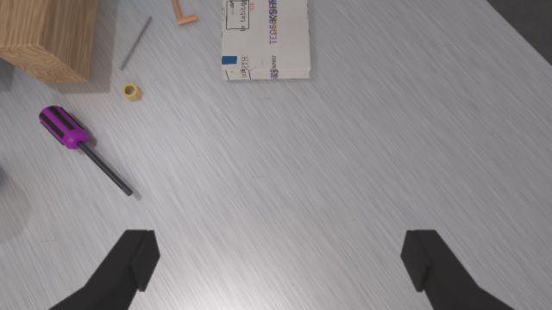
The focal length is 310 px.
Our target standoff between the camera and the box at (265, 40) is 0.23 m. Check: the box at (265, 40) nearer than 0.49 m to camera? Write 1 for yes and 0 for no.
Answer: 1
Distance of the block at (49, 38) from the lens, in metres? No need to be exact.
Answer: ~0.29 m
